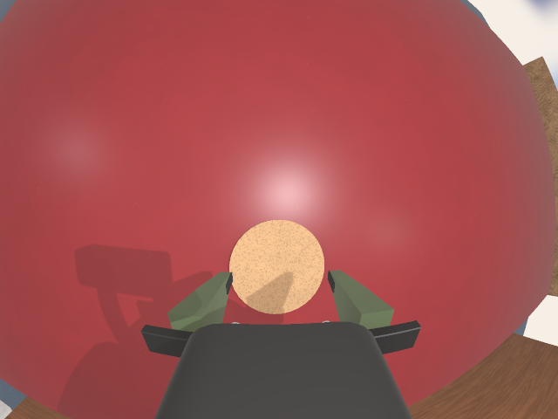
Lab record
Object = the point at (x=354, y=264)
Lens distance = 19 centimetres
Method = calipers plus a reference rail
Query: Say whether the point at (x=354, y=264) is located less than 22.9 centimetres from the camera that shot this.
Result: Yes.
